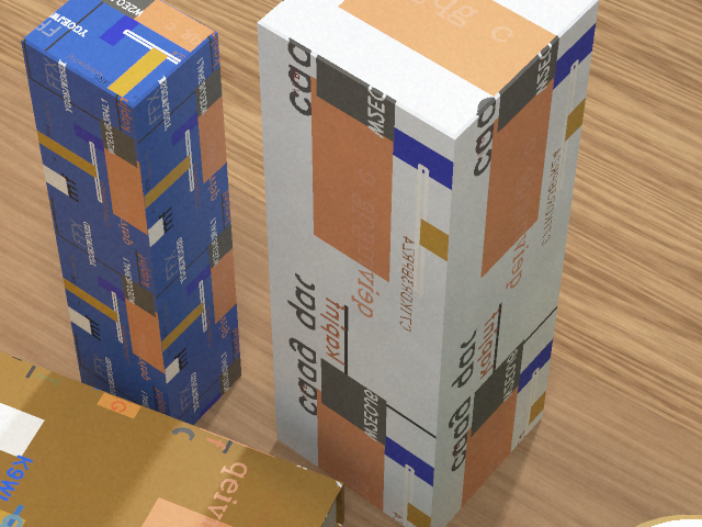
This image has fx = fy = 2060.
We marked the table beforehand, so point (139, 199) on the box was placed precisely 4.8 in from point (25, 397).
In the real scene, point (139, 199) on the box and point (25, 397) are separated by 4.8 in, point to point.
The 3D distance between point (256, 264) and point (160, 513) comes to 5.3 in.
